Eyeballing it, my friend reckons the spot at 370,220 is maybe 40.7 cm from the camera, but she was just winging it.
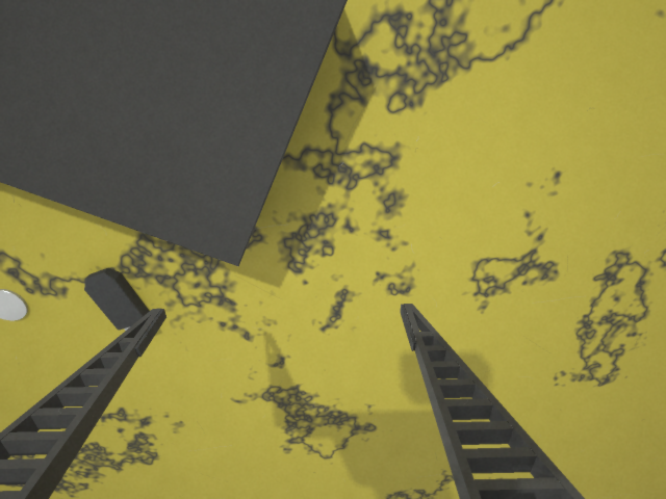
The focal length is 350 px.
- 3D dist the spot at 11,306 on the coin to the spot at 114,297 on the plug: 6.9 cm.
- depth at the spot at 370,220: 21 cm.
